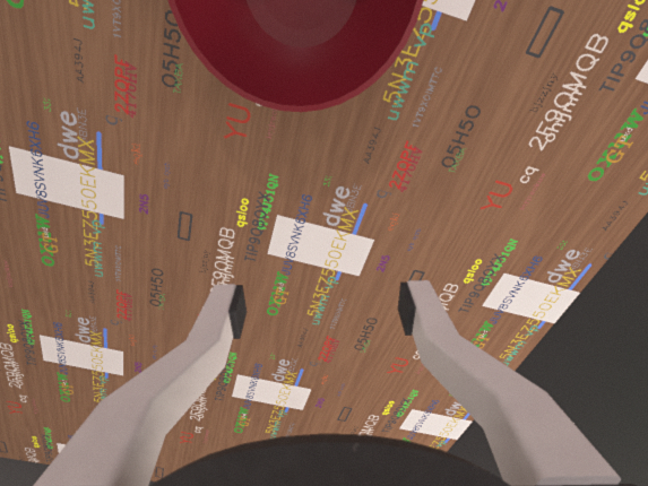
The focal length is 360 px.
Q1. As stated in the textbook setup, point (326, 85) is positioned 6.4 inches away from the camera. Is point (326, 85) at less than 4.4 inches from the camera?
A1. No.

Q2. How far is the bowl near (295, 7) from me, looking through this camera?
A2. 6.4 inches from the camera.

